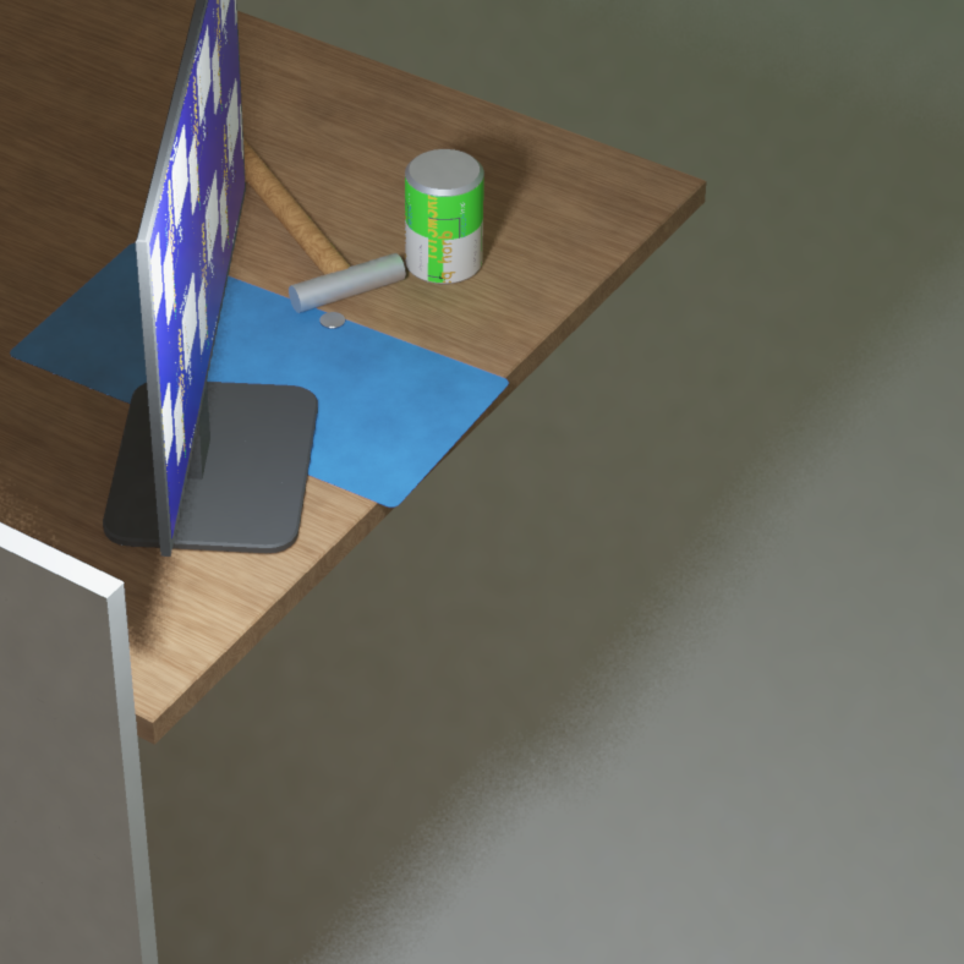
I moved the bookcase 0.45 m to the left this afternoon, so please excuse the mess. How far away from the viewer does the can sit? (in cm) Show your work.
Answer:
True span ≈ 7.2 cm
Edges: (405, 216), (482, 216)
Apparent span = 482 - 405 = 77 px
Focal length ≈ 2920 px
Depth = focal length · true span / apparent span = 2920 · 7.2 / 77 = 273.0 cm
